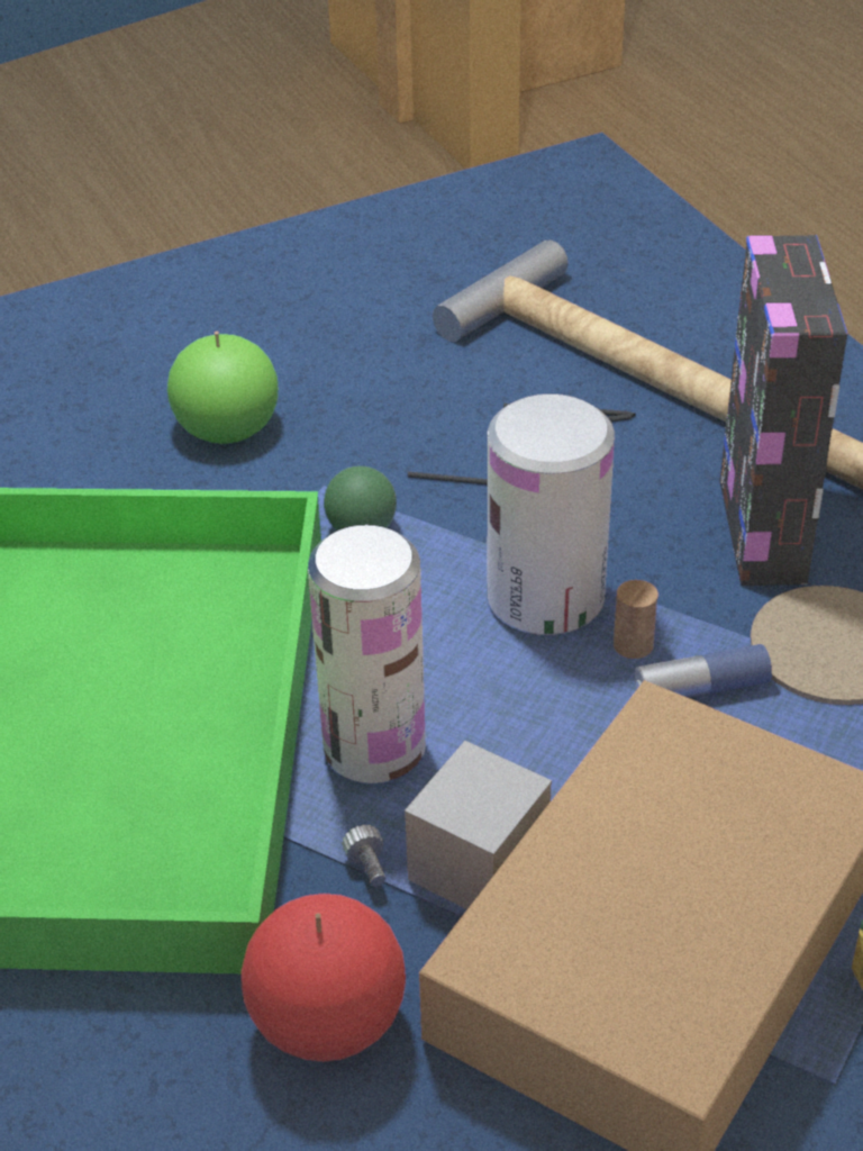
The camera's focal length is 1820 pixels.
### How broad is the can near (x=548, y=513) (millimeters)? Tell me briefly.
64mm wide.

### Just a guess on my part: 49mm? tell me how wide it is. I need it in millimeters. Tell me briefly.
Just about 64mm.

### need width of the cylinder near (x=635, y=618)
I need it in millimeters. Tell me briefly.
The cylinder near (x=635, y=618): about 21mm.

